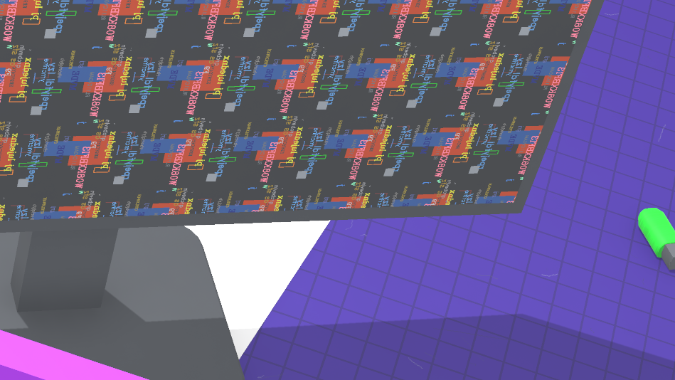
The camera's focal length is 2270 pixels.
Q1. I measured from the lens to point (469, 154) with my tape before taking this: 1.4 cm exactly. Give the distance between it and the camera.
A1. Roughly 1.45 m. The 1.4 cm figure must have the wrong number or unit.

